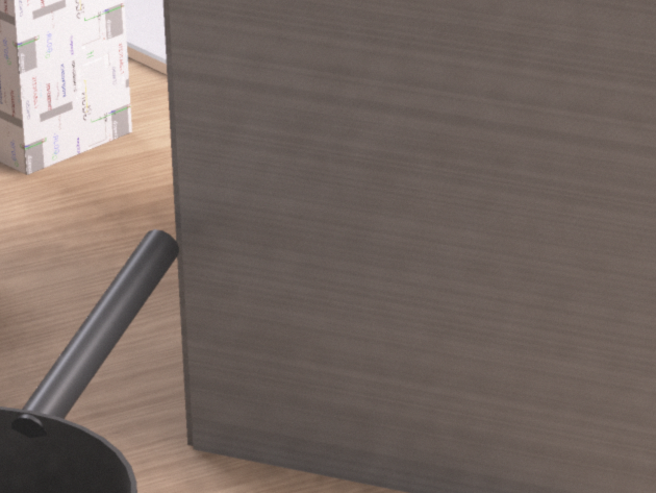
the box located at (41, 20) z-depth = 286 cm
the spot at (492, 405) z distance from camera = 246 cm
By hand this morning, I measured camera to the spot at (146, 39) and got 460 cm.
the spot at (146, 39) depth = 460 cm
